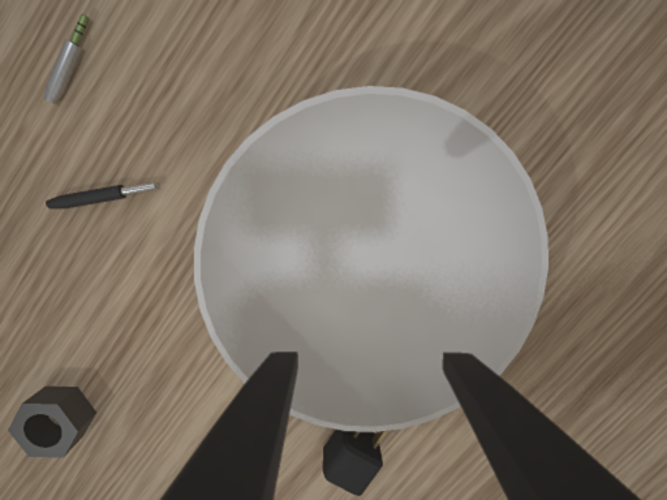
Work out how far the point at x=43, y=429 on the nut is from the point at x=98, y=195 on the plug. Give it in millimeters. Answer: ~138 millimeters
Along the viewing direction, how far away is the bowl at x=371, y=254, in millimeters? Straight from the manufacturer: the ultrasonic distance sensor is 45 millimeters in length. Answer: ~198 millimeters
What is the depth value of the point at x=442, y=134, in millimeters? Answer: ~170 millimeters
